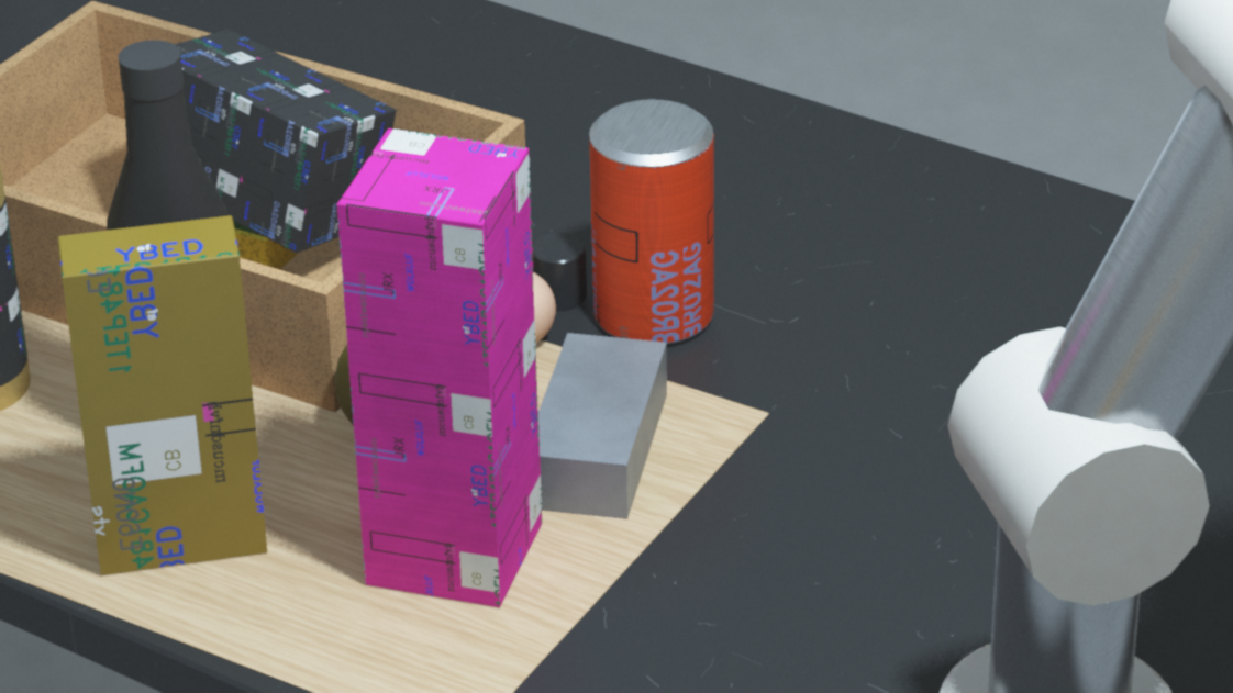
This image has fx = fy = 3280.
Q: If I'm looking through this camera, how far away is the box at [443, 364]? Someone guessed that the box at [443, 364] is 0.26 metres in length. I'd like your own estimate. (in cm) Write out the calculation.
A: Real span ~ 23.3 cm
Edges: (431, 135), (448, 599)
Apparent span = sqrt((448 - 431)**2 + (599 - 135)**2) = 464 px
Depth = focal length * real span / apparent span = 3280 * 23.3 / 464 = 164.7 cm
